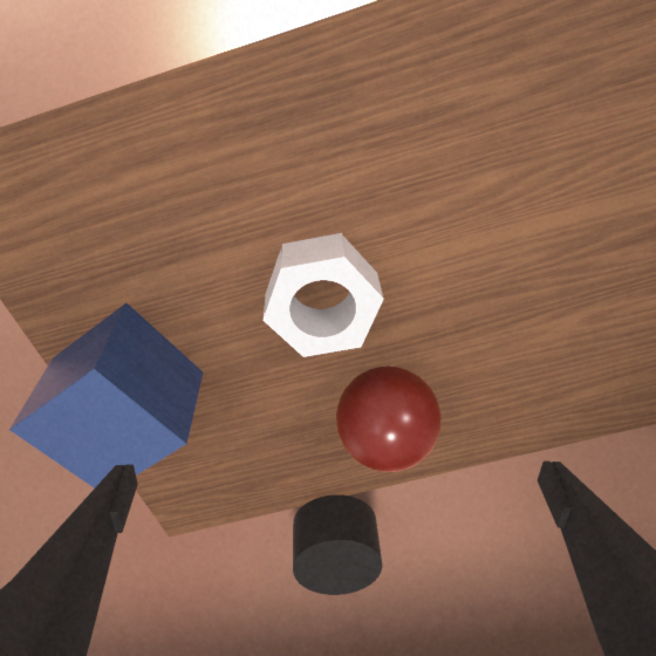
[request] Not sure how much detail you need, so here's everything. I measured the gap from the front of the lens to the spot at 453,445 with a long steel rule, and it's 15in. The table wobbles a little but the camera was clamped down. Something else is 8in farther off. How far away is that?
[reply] 23in.
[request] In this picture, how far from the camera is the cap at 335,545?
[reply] 14.7in.
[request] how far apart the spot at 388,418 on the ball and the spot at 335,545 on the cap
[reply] 4.9in.
